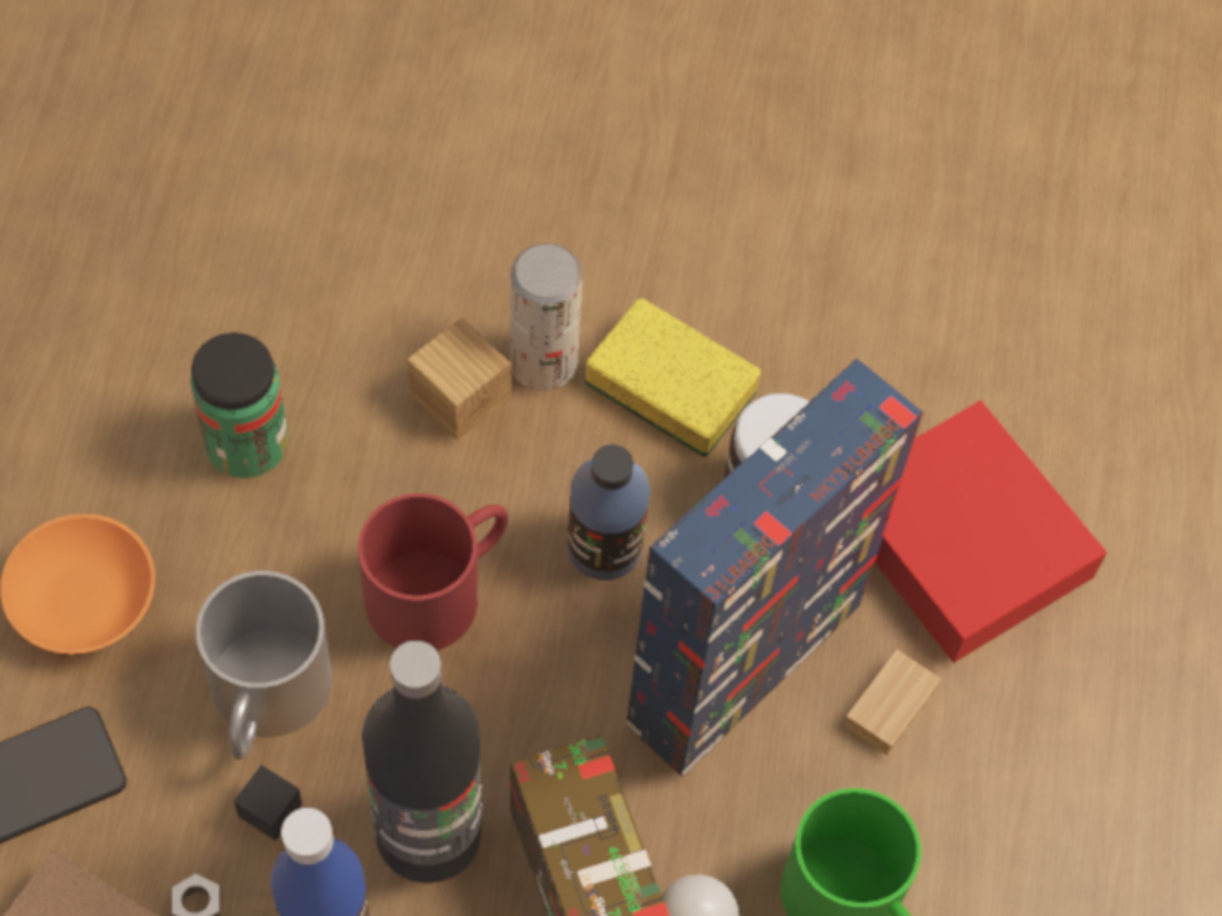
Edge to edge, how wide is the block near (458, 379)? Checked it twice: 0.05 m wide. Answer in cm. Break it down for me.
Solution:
Actual size ≈ 5.0 cm (as stated)
Answer: 5.0 cm
